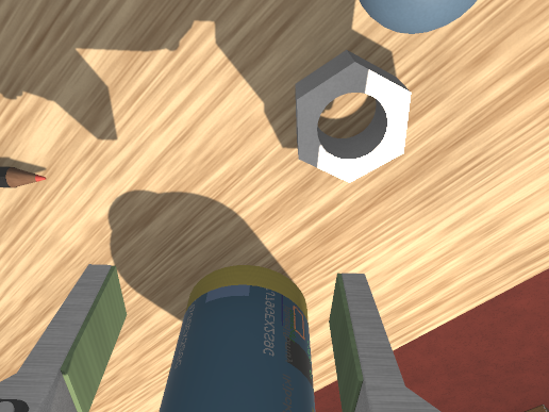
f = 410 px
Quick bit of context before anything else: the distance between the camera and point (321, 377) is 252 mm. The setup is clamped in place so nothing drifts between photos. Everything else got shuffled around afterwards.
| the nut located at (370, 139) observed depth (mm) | 158 |
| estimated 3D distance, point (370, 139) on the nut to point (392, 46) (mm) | 34 |
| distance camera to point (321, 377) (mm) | 252 |
